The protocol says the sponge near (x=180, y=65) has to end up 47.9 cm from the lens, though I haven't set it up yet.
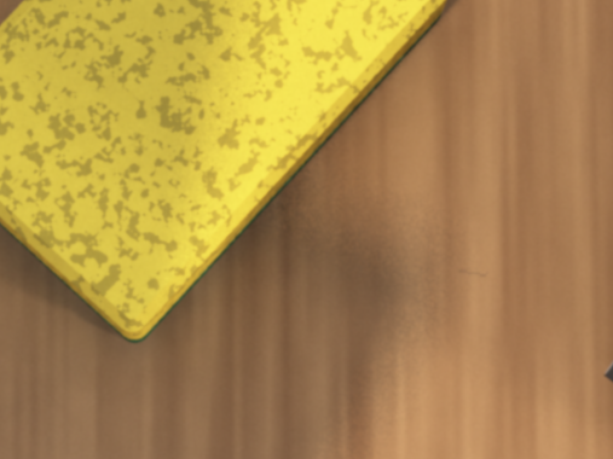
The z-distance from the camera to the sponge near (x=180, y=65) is 58 cm.
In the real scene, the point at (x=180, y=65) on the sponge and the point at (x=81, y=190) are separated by 2.9 cm, point to point.
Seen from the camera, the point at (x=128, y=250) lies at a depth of 57.5 cm.
